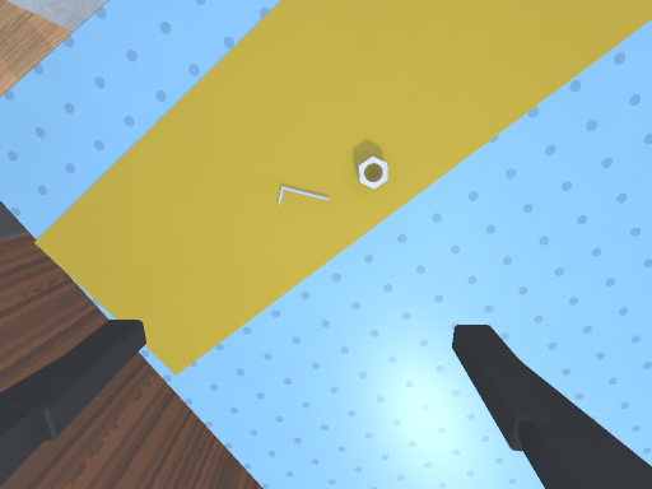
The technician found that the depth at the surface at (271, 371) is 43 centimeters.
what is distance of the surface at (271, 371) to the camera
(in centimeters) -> 43 centimeters
